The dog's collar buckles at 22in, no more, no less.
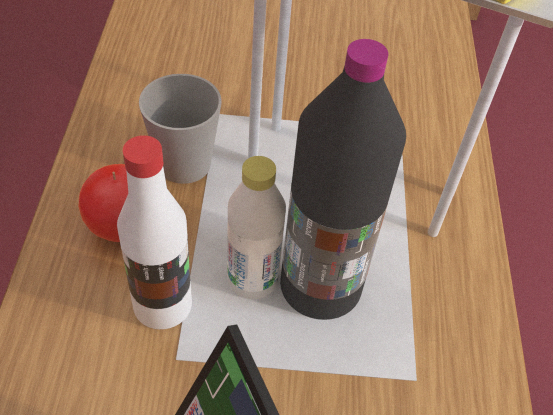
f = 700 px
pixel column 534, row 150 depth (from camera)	72in
